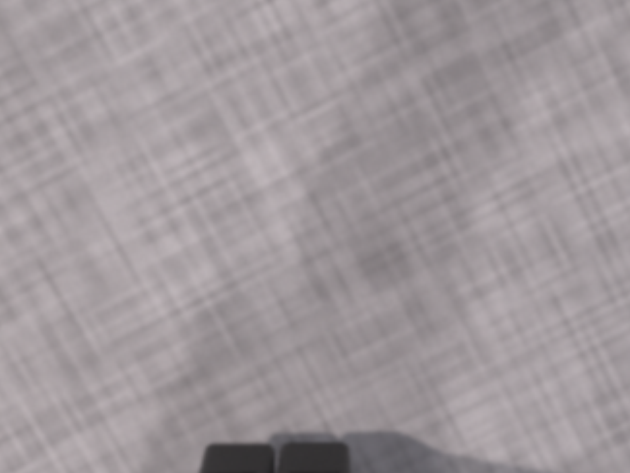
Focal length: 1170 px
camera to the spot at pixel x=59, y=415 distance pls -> ~20 centimeters.
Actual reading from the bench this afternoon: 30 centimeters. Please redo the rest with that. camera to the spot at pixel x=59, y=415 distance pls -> 30 centimeters.
